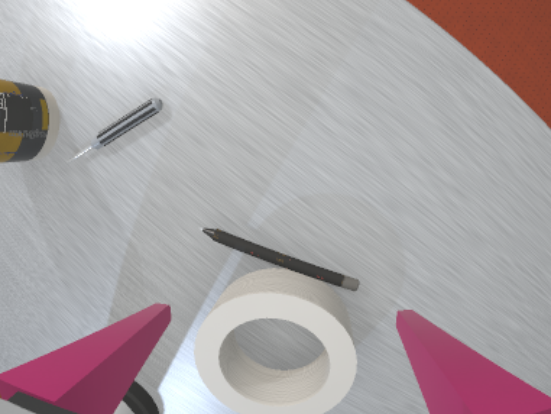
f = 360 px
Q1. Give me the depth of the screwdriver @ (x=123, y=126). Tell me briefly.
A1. About 10 inches.

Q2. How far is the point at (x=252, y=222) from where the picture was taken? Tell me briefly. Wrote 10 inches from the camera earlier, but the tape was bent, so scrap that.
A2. Somewhere near 10.4 inches.

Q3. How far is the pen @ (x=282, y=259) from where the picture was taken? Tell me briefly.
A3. About 10.1 inches.

